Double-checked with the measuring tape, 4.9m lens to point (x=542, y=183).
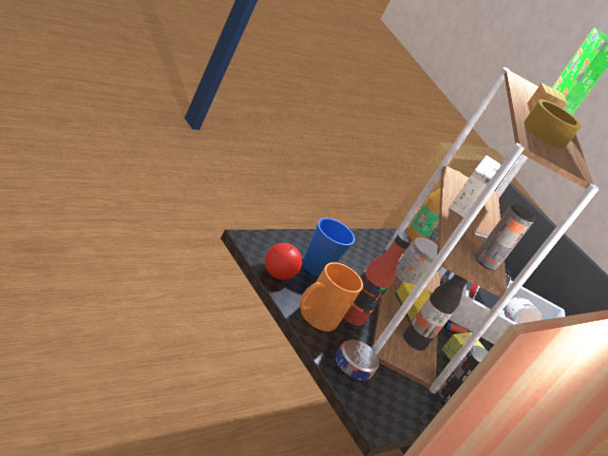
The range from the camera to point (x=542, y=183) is 4.9m.
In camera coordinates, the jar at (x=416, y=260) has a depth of 1.84m.
